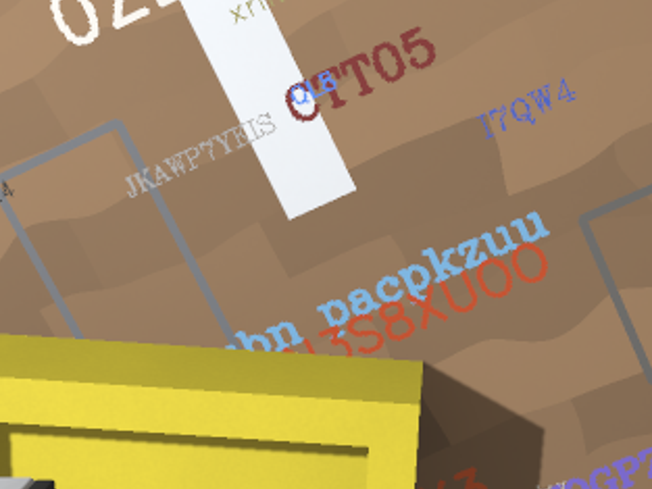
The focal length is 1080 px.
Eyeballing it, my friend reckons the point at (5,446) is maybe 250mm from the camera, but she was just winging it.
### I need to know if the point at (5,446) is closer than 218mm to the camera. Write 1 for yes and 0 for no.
1

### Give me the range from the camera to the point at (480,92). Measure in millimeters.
168

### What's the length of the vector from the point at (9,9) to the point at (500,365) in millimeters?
97

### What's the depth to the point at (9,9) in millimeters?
173

